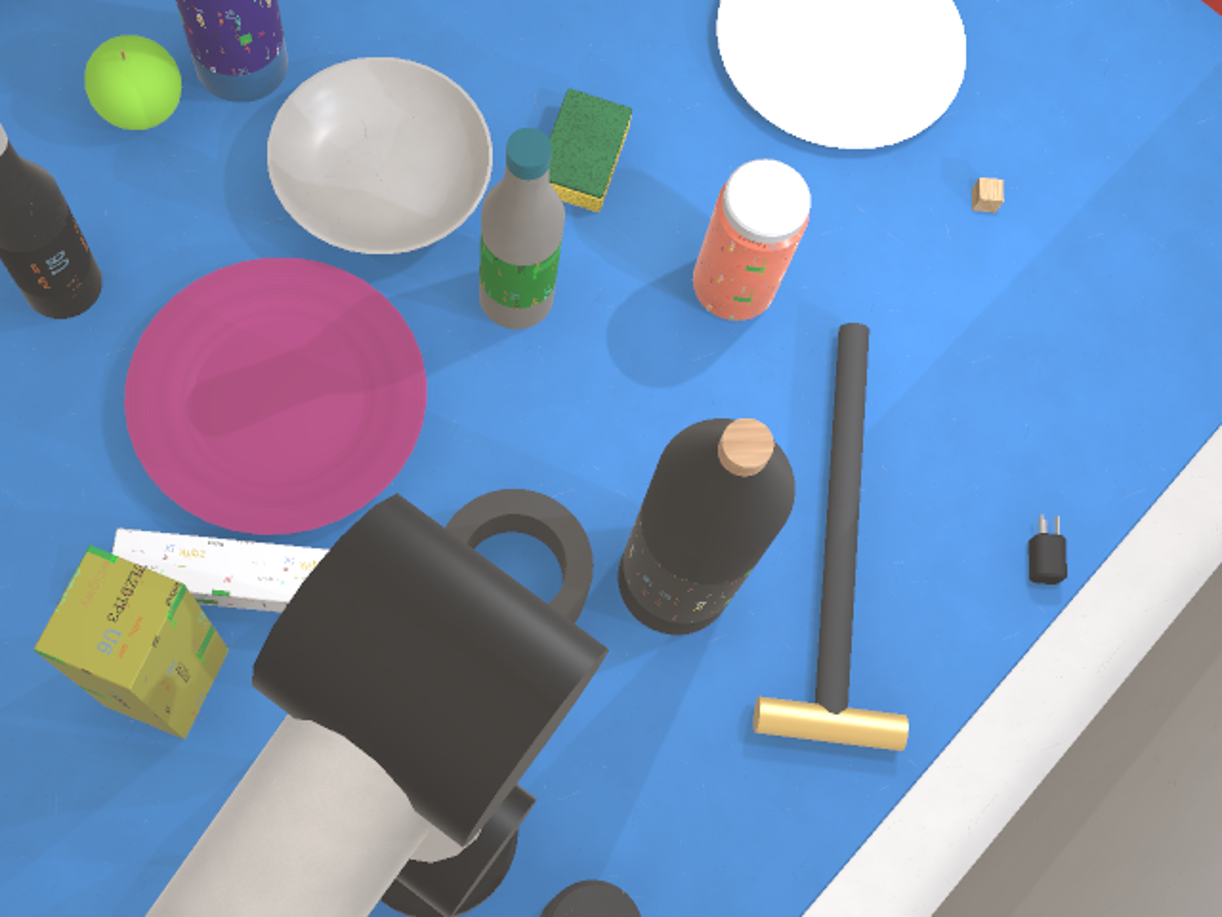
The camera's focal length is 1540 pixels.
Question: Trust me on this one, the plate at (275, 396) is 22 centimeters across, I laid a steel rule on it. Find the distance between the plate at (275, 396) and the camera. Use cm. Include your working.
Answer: True size = 22.0 cm (as stated)
Endpoints: (125, 396), (424, 396)
Size in the image = 424 - 125 = 299 px
Depth = focal length * true size / size in the image = 1540 * 22.0 / 299 = 113.3 cm
